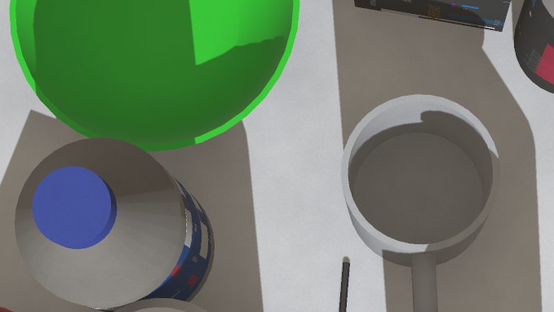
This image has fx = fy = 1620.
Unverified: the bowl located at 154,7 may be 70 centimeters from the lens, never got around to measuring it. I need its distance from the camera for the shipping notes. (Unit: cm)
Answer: About 78.9 centimeters.
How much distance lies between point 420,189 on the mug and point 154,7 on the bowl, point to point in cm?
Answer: About 15.7 centimeters.
